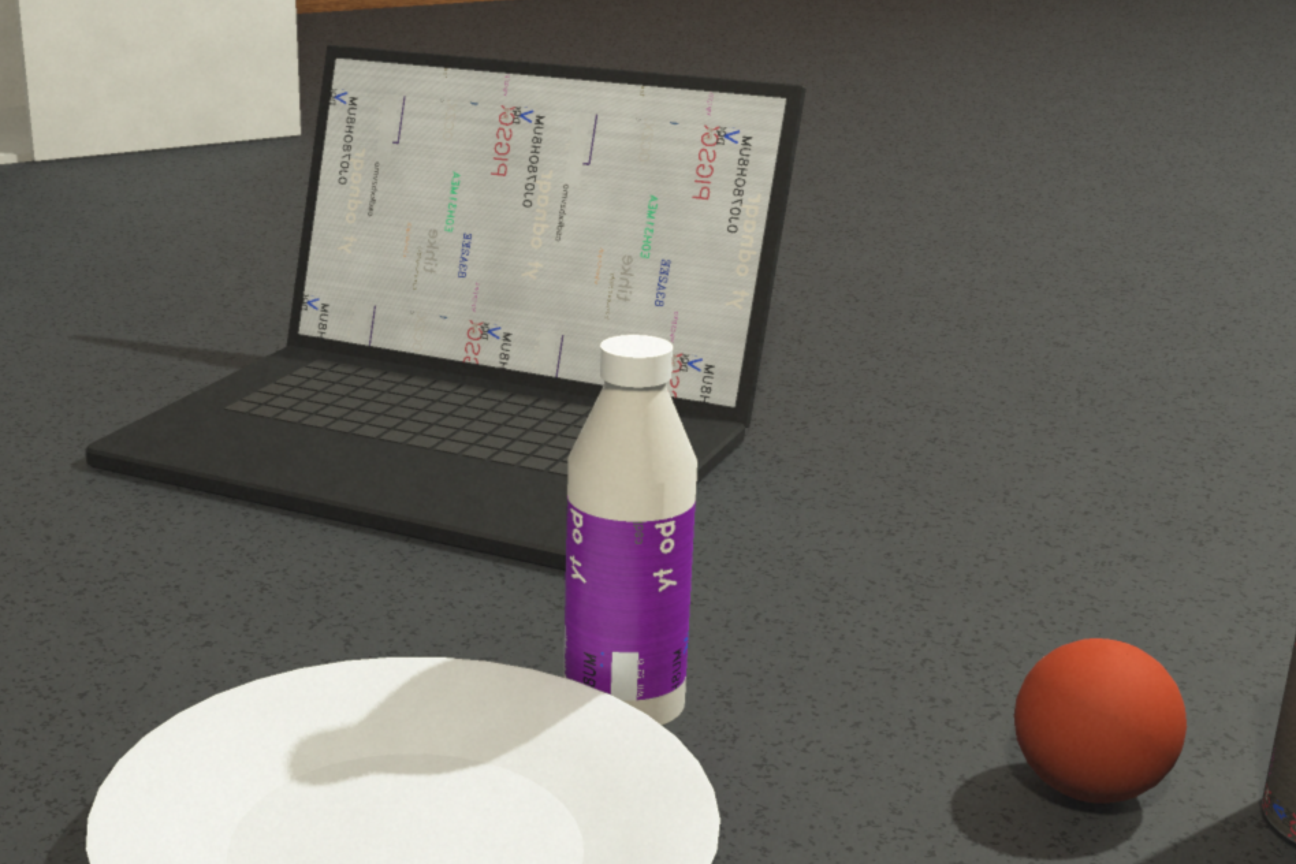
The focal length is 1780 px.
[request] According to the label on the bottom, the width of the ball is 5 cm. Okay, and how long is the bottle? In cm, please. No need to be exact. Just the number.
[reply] 12
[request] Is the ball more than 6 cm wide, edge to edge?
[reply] No
